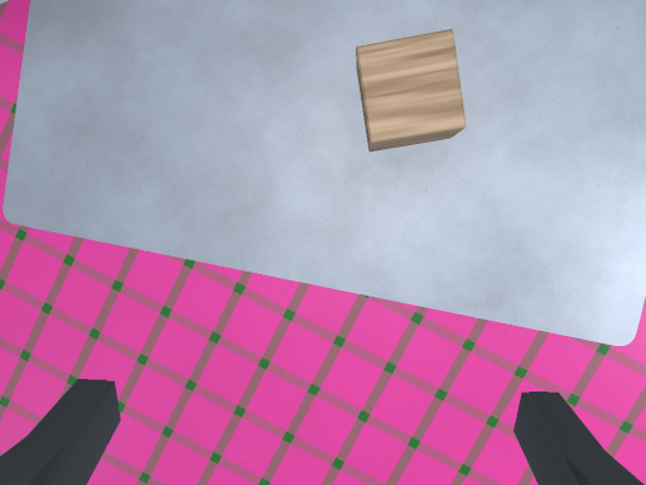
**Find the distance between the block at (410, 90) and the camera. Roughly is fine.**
23 centimetres

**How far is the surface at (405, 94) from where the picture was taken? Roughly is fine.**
23 centimetres

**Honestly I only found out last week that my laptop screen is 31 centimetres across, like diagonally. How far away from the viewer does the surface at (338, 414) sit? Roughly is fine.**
28 centimetres

